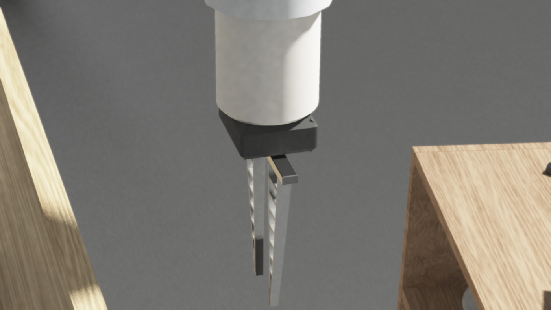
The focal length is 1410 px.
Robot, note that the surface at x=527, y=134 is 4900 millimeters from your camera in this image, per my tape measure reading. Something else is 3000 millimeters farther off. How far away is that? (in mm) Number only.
7900
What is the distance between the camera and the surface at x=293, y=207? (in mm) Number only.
4415
